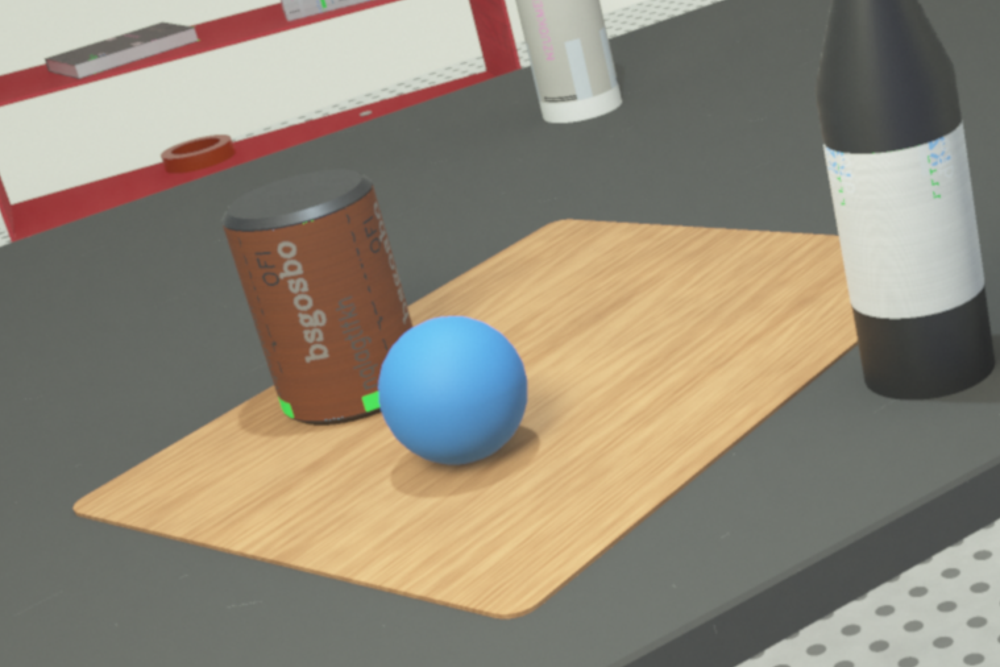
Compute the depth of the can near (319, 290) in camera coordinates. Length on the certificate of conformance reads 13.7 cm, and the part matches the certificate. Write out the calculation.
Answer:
Physical span = 13.7 cm (given)
Endpoints: (289, 178), (365, 416)
Span in the image = √((365 − 289)² + (416 − 178)²) = 250 px
Focal length ≈ 1760 px
Distance = focal length × physical span / span in the image = 1760 × 13.7 / 250 = 96.4 cm
